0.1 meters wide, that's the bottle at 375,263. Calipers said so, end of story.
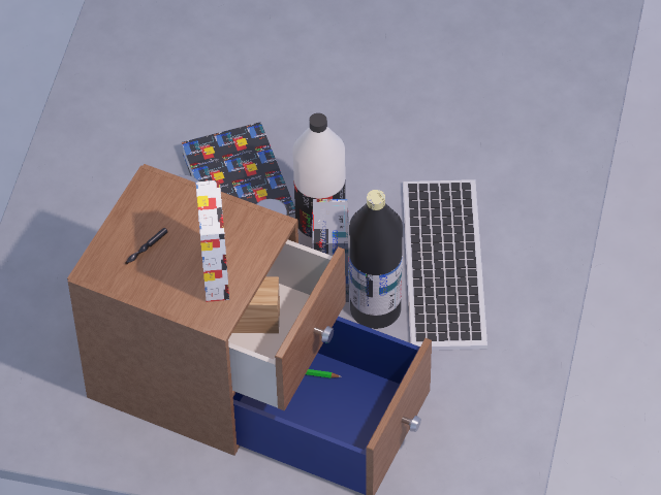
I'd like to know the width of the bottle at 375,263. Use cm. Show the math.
Actual size ≈ 10.0 cm (your figure)
Answer: 10.0 cm
